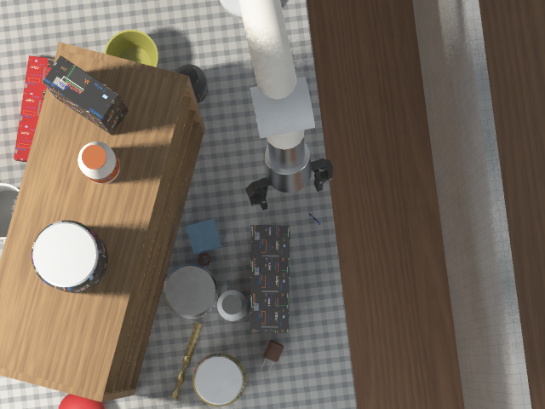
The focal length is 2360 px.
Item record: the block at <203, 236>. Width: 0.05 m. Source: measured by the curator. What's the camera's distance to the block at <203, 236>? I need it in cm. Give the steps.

True size: about 5.0 cm (your figure)
Edge pixels: (190, 240), (217, 233)
Apparent size = sqrt((217 - 190)^2 + (240 - 233)^2) = 28 px
Distance from the camera = focal length * true size / apparent size = 2360 * 5.0 / 28 = 421.4 cm
